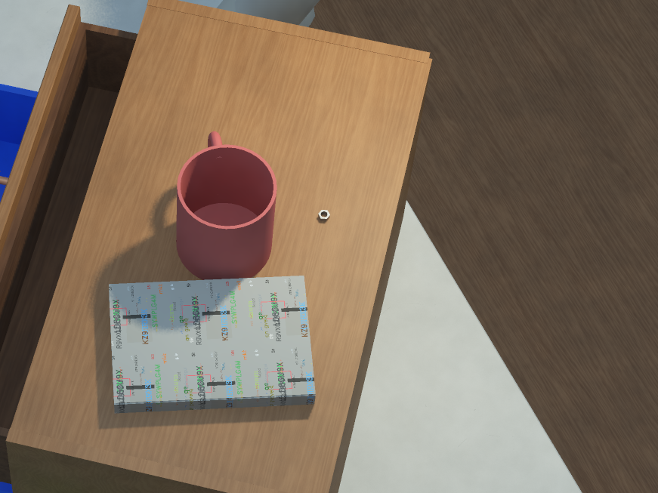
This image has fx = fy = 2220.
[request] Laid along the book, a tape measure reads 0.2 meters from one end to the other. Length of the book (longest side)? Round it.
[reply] The overall length of the book works out to 0.2 meters.
